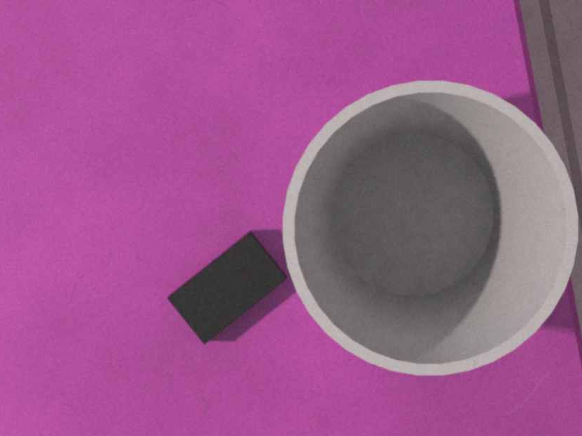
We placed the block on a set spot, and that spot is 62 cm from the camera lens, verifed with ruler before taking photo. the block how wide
1.5 cm
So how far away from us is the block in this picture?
62 cm
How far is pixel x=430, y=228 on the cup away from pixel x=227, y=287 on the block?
5.3 cm
